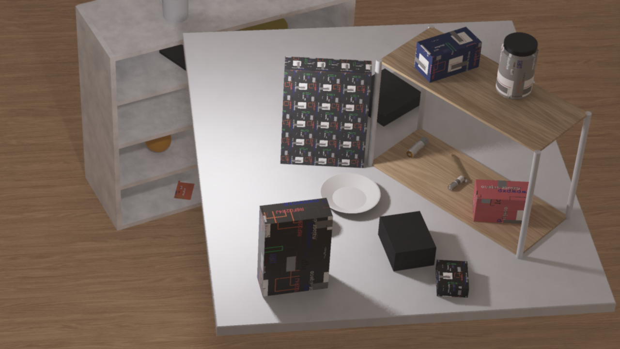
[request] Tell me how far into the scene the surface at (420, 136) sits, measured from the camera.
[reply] I'd say 13.6 feet.
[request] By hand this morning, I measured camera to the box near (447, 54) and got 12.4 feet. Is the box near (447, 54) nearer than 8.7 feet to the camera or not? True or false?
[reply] false
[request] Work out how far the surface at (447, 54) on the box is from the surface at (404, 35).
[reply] I get 2.3 feet.
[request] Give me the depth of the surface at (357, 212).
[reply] Depth: 12.8 feet.
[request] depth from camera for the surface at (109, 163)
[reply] Depth: 16.7 feet.
